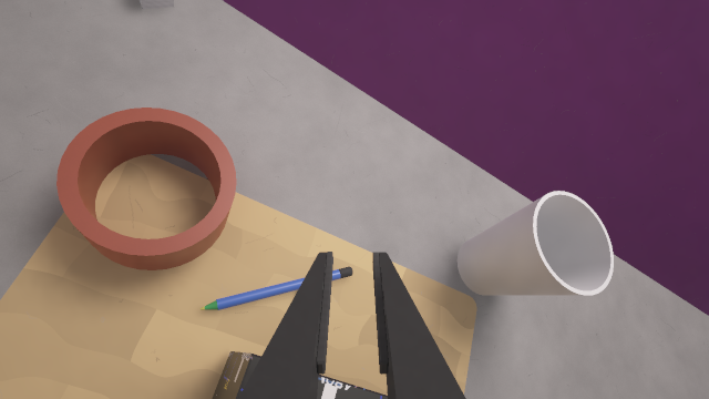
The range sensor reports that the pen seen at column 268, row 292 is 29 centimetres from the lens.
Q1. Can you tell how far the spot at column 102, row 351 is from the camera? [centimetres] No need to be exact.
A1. Approximately 25 centimetres

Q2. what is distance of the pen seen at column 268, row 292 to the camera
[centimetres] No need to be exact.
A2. 29 centimetres

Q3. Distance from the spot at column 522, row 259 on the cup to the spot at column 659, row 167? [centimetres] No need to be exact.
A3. Approximately 64 centimetres

